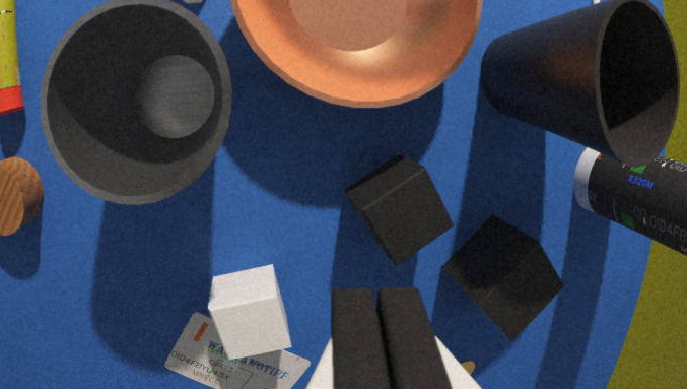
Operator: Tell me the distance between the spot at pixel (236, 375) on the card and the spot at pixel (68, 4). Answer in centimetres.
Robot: 25cm
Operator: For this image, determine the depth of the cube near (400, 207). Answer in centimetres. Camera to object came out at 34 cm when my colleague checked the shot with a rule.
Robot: 34cm
